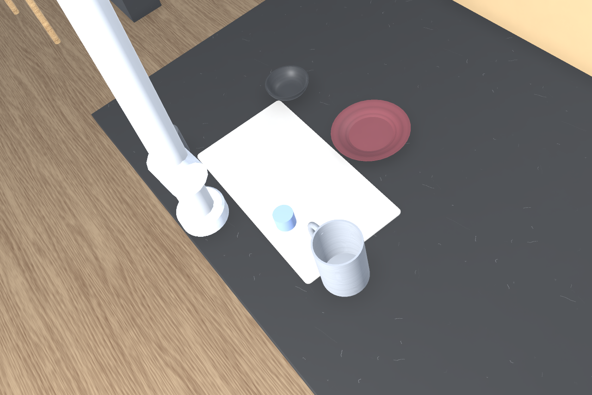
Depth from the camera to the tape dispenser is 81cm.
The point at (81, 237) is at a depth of 190.7cm.
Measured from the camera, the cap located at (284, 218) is 97.6cm away.
